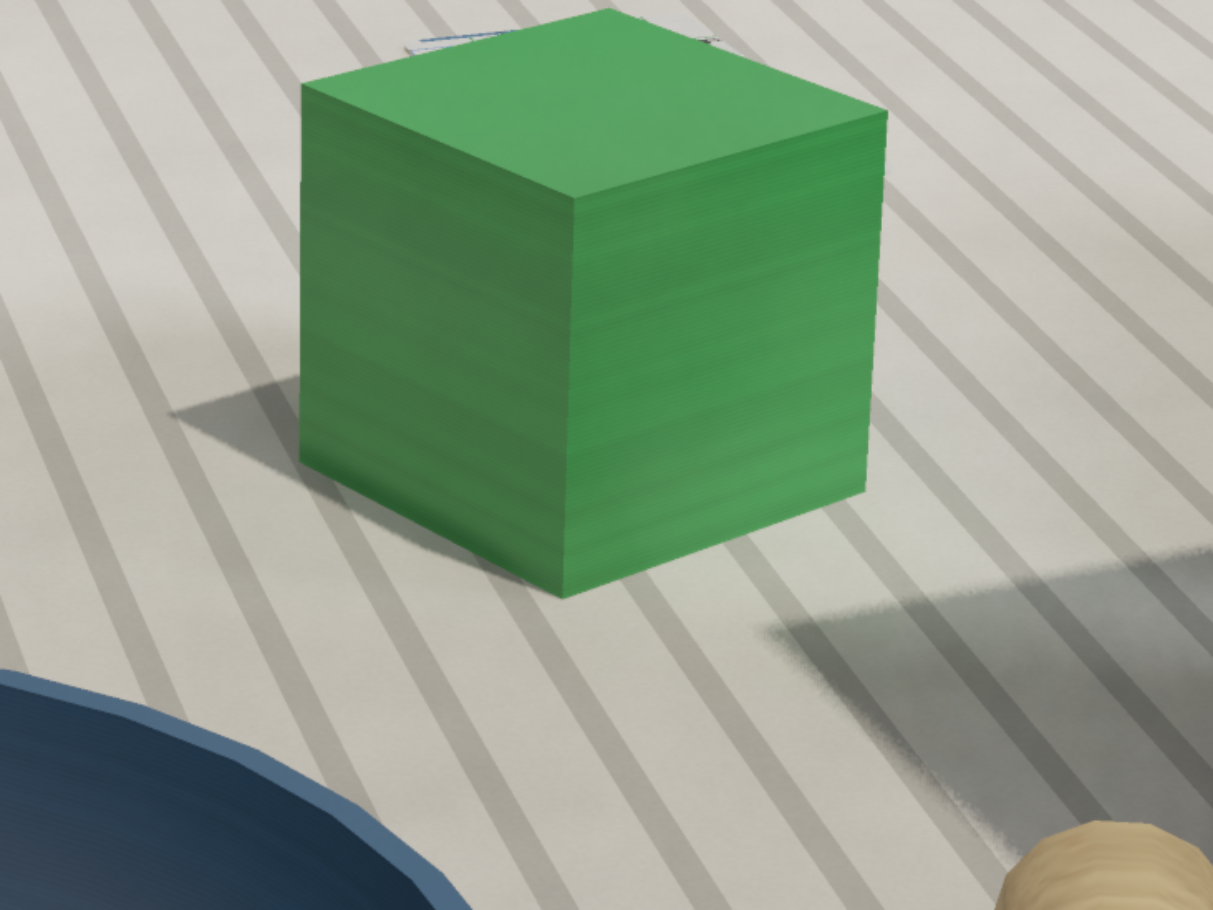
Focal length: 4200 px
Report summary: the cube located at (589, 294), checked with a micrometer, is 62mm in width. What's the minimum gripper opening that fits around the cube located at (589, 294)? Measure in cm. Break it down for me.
Real span ≈ 6.2 cm, as given
No estimate is needed, so the answer is 6.2 cm.
